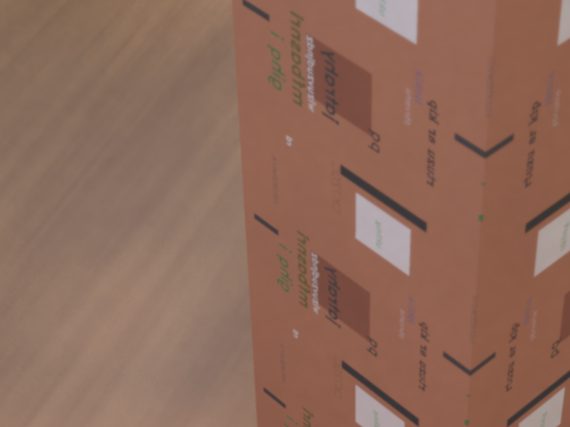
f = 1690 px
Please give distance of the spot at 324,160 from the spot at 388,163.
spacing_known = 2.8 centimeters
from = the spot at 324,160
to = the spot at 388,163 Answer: 2.8 centimeters
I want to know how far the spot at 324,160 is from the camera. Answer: 45.9 centimeters
